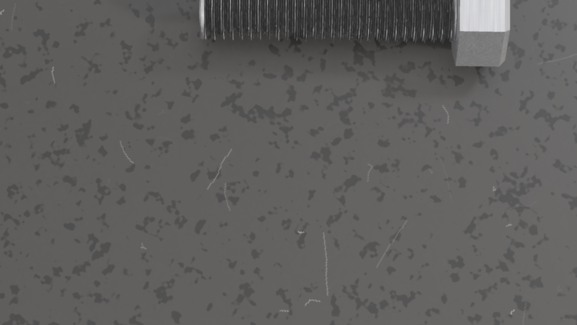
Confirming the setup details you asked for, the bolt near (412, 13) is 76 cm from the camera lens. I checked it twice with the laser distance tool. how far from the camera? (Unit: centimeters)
You said it's 76 cm.
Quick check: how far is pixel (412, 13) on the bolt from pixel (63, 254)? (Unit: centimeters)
Straight line: 19 cm.
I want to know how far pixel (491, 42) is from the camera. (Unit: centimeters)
It's 75.2 cm away.
